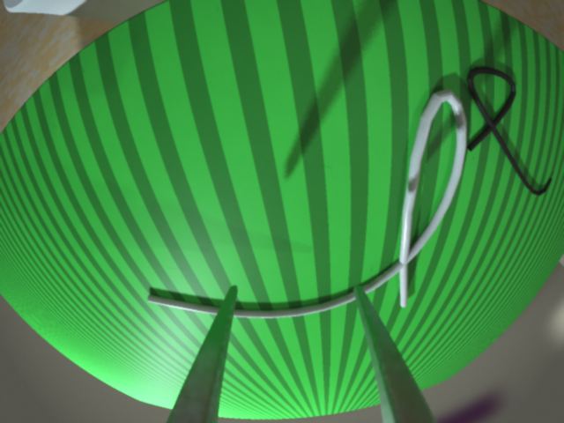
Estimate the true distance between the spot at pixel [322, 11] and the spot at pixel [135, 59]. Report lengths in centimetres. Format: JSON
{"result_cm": 8.7}
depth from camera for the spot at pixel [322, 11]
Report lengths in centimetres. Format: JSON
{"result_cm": 6.8}
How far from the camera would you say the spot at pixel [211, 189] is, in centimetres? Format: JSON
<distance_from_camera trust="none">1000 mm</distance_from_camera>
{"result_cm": 11.2}
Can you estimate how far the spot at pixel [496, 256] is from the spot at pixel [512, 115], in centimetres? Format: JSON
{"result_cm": 14.6}
